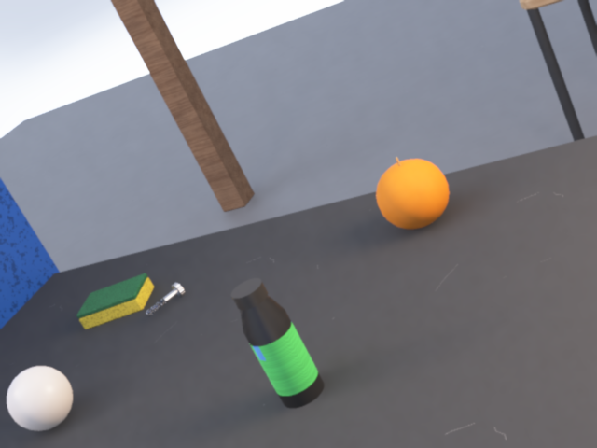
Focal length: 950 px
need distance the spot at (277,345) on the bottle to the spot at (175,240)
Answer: 2.52 m
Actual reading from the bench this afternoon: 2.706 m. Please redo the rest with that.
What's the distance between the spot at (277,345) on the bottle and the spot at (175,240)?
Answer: 2.706 m
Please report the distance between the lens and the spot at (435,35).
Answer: 4.456 m
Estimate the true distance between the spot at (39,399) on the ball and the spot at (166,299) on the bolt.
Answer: 0.248 m
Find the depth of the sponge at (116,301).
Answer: 1.309 m
